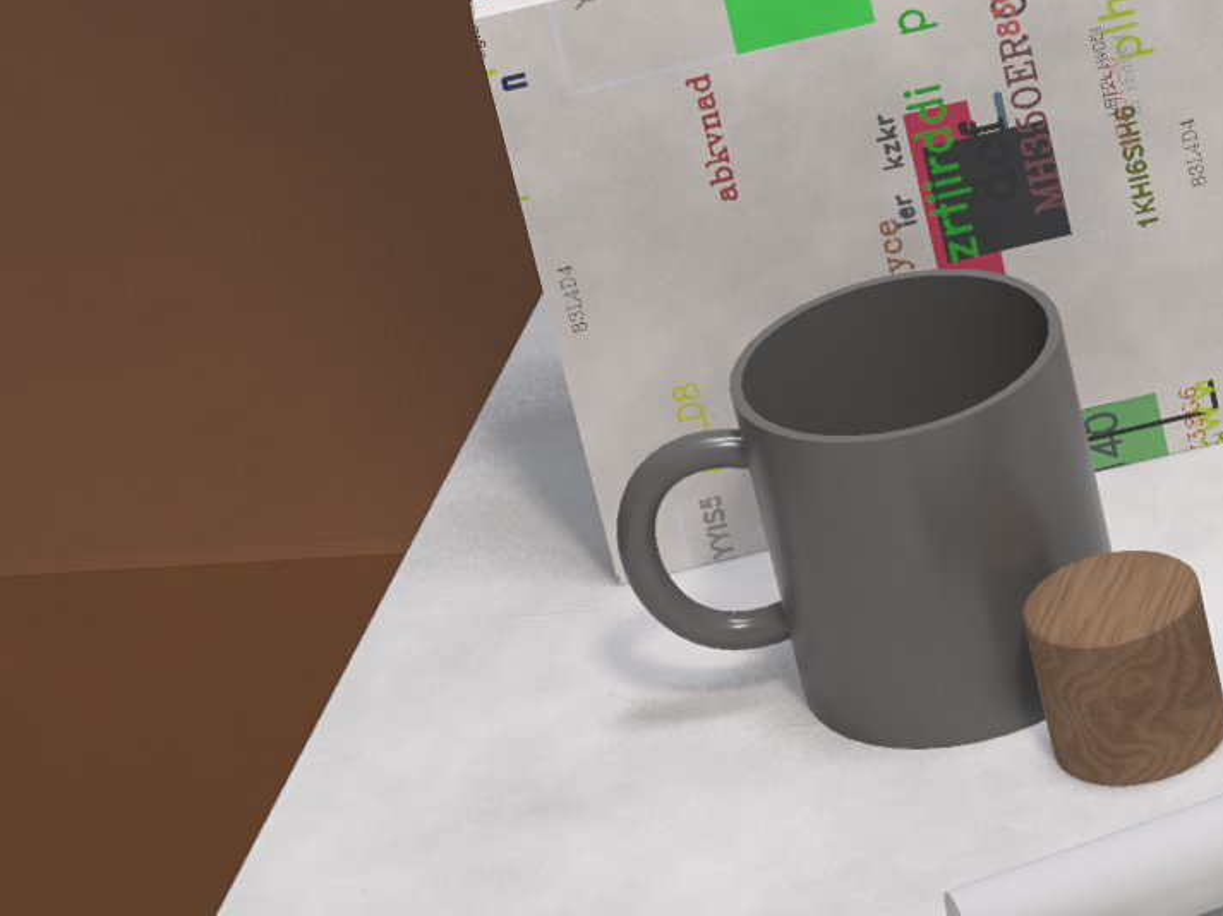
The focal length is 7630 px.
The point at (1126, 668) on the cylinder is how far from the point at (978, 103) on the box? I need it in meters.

0.18 meters

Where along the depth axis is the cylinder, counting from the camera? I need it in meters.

1.85 meters

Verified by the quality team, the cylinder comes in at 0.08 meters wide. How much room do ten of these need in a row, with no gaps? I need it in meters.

0.8 meters

